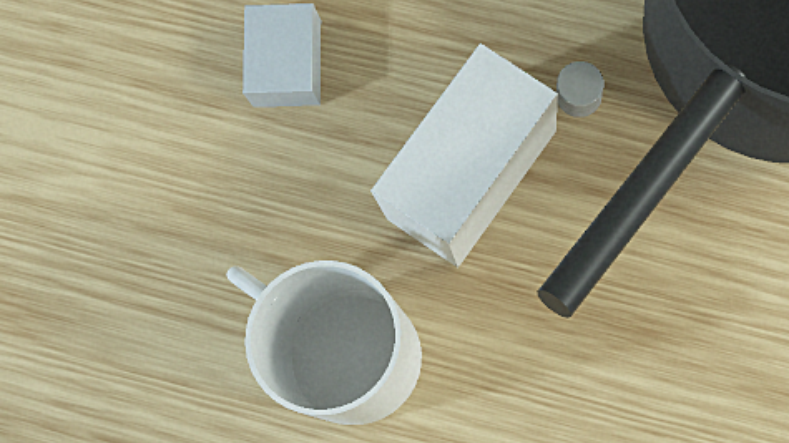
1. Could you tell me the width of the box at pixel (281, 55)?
1.9 inches
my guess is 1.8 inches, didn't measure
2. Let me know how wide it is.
1.9 inches
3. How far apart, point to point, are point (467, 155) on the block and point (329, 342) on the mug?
6 inches
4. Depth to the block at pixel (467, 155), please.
25.3 inches
